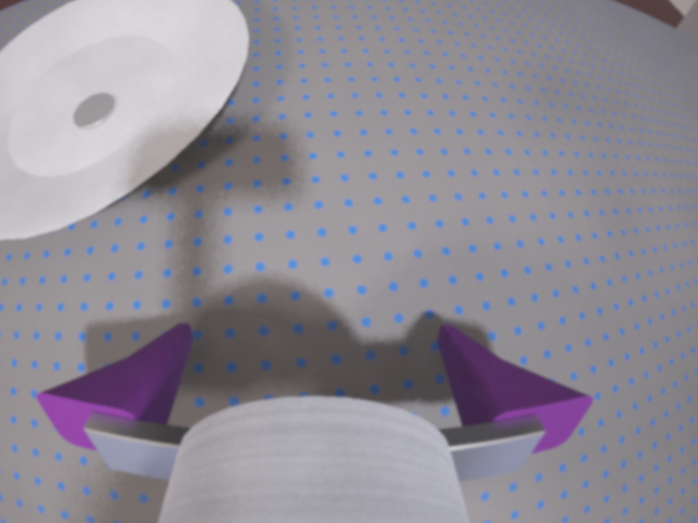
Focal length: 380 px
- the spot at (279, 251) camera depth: 0.13 m.
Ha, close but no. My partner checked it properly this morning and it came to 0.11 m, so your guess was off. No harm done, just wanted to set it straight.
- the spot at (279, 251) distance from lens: 0.11 m.
